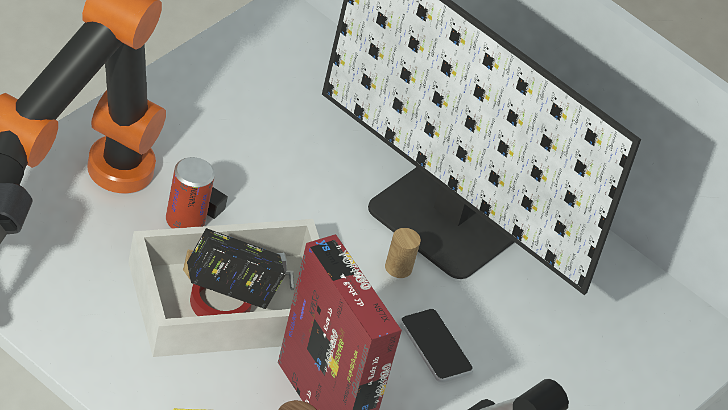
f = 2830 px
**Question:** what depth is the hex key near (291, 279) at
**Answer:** 462 centimeters

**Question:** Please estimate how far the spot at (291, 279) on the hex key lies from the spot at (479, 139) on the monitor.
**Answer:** 38 centimeters

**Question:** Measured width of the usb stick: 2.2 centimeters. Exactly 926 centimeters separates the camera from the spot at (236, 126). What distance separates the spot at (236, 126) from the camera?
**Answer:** 926 centimeters

